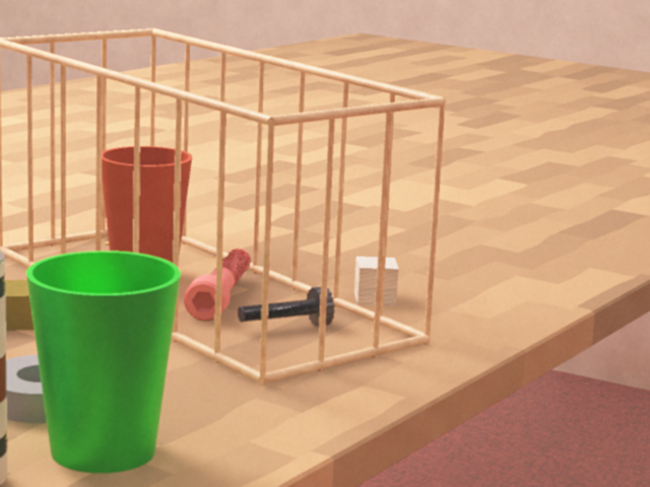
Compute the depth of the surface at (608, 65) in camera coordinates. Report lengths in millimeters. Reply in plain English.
Approximately 3299 mm.
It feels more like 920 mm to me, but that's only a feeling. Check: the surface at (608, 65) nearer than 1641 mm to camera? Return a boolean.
False
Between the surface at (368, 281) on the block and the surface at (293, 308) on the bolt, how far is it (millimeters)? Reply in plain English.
Around 86 mm, point to point.
